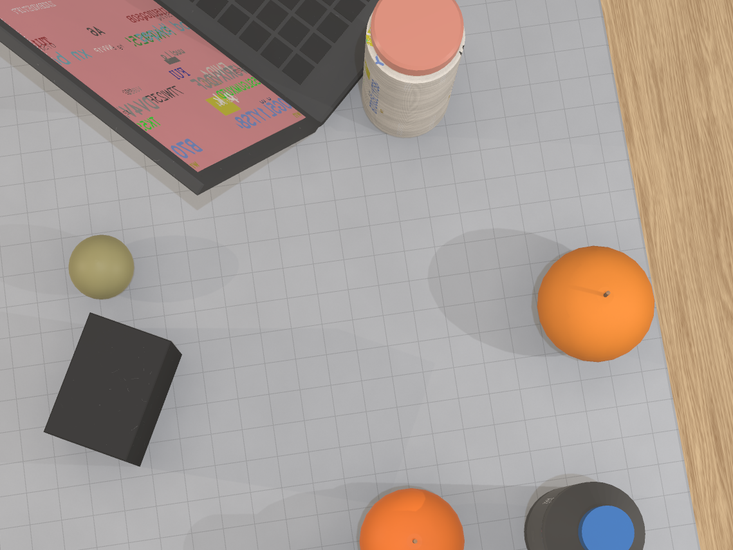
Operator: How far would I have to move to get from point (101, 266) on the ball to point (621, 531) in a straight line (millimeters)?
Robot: Approximately 370 millimeters.
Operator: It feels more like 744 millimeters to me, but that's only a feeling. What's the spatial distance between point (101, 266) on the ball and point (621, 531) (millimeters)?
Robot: Approximately 370 millimeters.
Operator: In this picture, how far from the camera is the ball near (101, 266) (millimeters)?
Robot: Approximately 971 millimeters.
